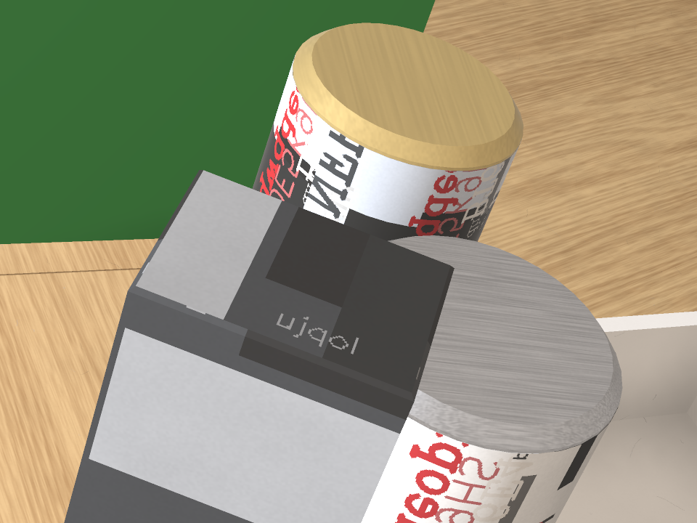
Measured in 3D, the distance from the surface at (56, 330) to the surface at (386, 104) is 0.142 m.
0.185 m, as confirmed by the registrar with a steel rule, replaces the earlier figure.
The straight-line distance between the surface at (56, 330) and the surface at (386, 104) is 0.185 m.
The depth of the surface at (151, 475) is 0.327 m.
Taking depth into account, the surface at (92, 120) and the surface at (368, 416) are 0.857 m apart.
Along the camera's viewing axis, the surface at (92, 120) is 1.133 m out.
